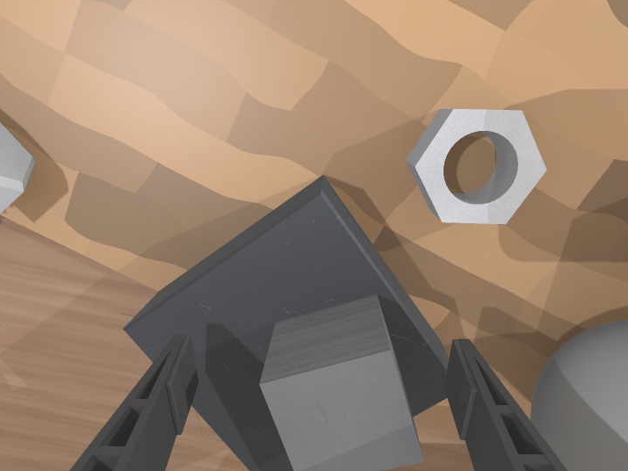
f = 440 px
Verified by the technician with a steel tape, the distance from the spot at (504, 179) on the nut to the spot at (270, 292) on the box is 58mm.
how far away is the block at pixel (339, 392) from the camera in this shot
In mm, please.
That's 73mm.
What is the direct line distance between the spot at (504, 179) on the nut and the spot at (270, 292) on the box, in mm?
58mm
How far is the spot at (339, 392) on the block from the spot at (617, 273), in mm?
I get 85mm.
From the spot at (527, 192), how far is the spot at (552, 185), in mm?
Straight line: 17mm.
